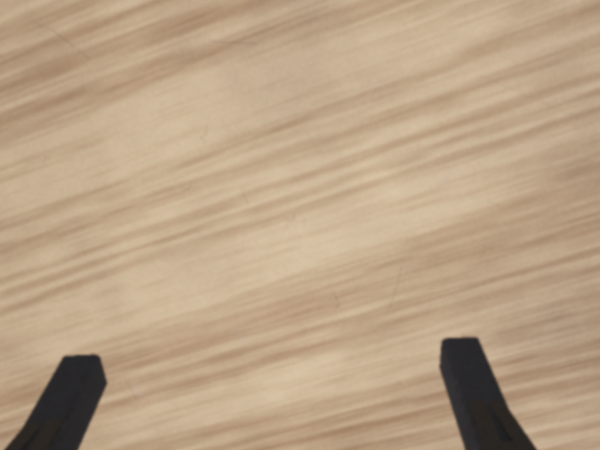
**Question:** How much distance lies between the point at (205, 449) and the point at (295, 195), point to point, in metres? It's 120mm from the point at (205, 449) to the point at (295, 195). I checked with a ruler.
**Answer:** It comes to 0.12 meters.

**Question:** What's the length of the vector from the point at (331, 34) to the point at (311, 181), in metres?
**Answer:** Straight line: 0.052 meters.

